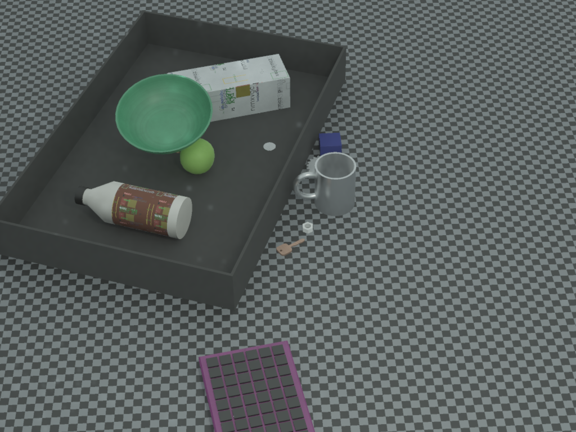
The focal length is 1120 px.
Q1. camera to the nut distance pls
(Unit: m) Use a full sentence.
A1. Along the camera's viewing axis, the nut is 1.8 metres out.

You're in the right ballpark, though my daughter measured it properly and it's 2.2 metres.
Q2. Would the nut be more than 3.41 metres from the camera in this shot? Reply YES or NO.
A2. NO

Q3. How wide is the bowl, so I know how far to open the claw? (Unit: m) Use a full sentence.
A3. Edge to edge, the bowl spans 0.19 metres.

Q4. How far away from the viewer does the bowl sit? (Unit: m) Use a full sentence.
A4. The camera depth at the bowl is 2.33 metres.

